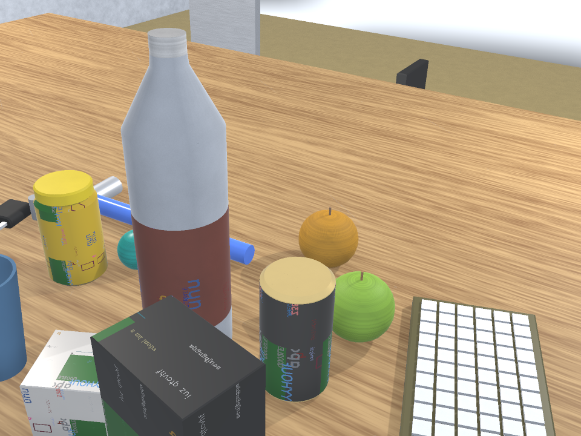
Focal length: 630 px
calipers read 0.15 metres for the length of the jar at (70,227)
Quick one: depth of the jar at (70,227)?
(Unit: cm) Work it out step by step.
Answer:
Physical size = 15.0 cm, as given
Edges: (59, 170), (82, 284)
Size in pixels = sqrt((82 - 59)**2 + (284 - 170)**2) = 116 px
Distance from the camera = focal length * physical size / size in pixels = 630 * 15.0 / 116 = 81.5 cm
